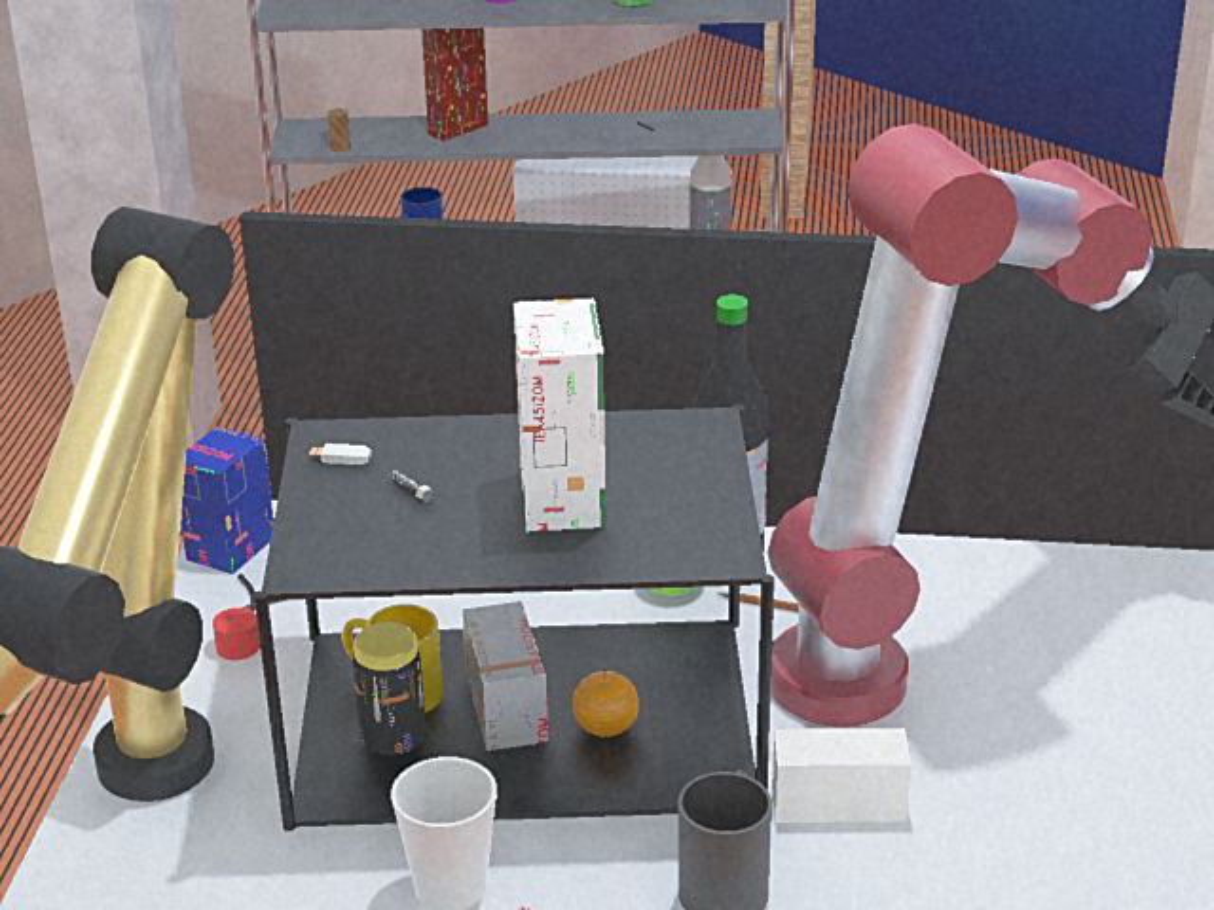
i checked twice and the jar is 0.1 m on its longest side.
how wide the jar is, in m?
0.05
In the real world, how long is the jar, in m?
0.1
